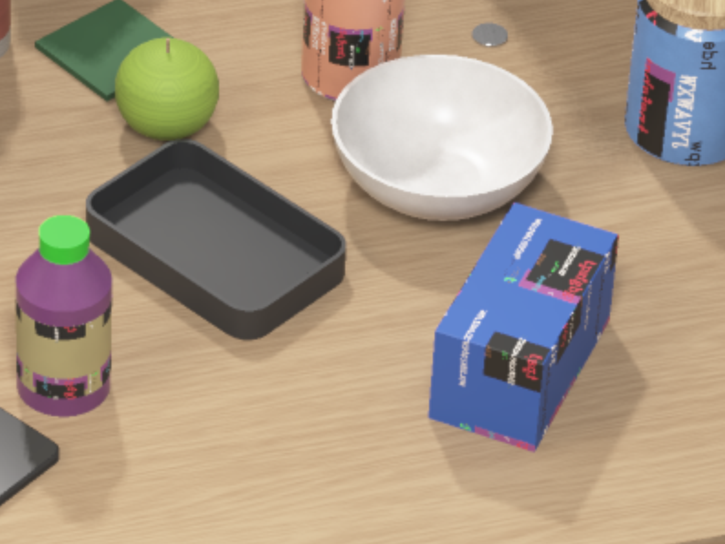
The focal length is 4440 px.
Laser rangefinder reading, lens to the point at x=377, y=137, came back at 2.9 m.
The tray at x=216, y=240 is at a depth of 2.83 m.
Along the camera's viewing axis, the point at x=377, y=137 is 2.9 m out.
